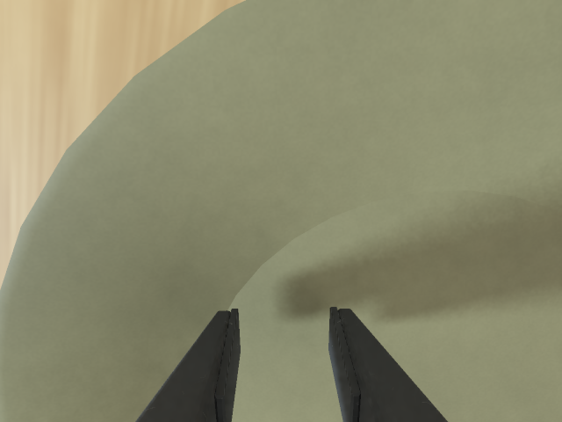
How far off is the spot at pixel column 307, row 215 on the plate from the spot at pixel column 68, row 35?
Around 2.7 in, point to point.
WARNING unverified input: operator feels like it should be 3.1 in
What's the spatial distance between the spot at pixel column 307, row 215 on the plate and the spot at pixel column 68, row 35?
Around 2.7 in, point to point.
